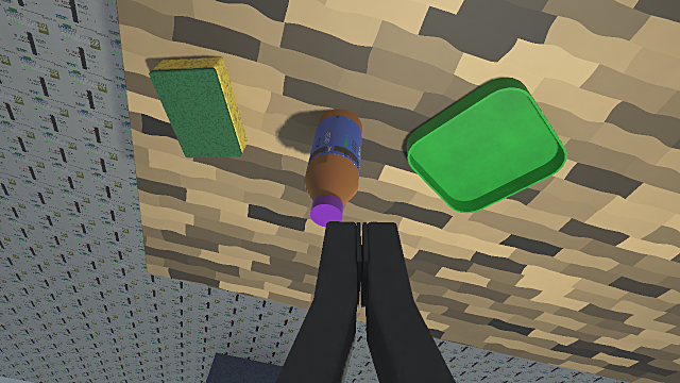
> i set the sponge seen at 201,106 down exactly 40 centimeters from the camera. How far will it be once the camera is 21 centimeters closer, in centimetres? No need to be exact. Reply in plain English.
It works out to 19 centimeters.
